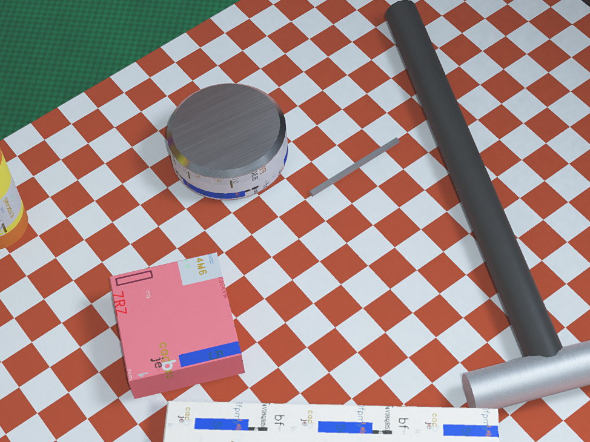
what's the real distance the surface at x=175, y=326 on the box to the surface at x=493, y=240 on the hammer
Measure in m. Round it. 0.22 m.
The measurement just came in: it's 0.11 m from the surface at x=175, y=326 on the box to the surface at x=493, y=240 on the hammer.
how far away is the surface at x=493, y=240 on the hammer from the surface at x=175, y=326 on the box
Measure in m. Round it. 0.11 m.
